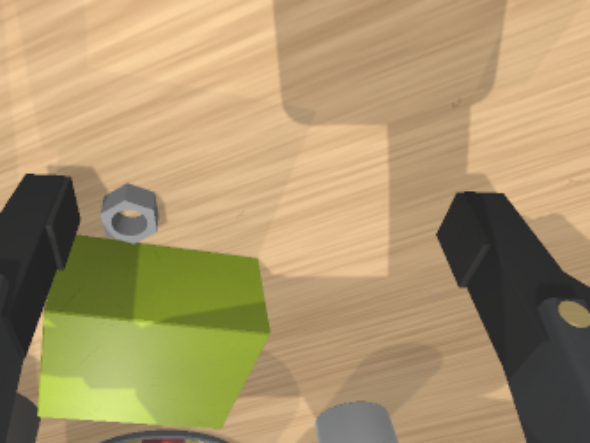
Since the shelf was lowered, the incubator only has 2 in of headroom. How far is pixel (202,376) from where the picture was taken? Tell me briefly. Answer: About 5.1 in from the camera.
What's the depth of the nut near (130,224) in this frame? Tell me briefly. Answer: Looks like 4.6 in.
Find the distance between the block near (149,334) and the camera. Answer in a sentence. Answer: It's 4.5 in away.
